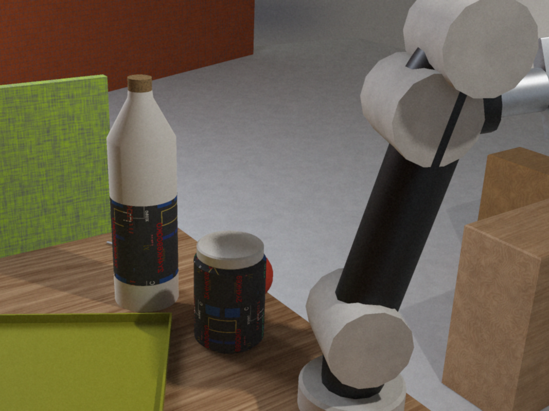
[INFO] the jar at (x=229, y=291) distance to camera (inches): 34.9
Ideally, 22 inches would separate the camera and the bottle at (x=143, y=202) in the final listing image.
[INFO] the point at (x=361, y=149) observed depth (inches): 152.8
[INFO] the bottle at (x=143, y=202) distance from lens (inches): 37.4
